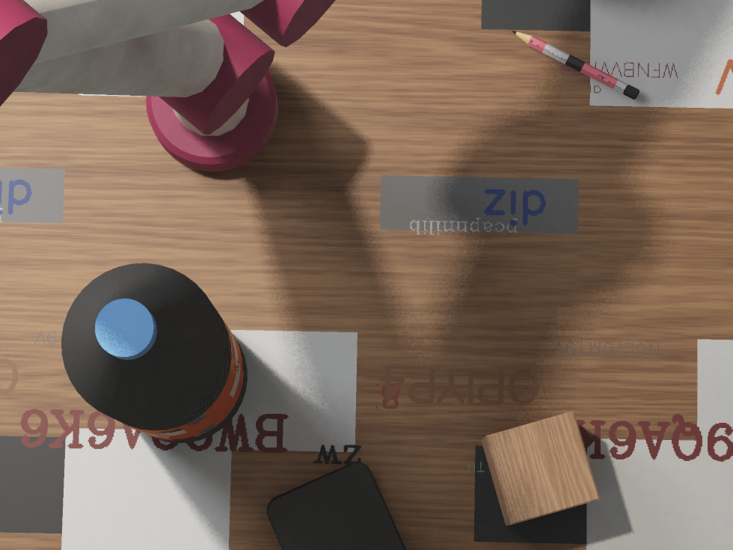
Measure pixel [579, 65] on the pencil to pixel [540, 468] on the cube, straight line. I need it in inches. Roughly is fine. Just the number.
11
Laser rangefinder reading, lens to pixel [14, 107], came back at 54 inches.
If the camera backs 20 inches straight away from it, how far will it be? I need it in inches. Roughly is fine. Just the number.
74
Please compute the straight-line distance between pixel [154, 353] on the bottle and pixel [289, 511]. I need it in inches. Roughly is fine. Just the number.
11
